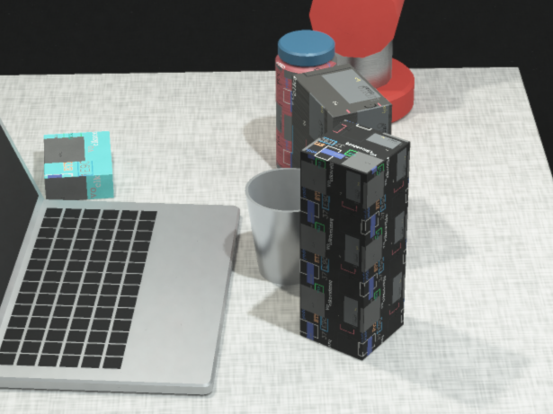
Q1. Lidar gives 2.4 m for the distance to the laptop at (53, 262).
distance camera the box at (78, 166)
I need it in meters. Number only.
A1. 2.6

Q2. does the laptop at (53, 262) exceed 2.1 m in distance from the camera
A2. yes

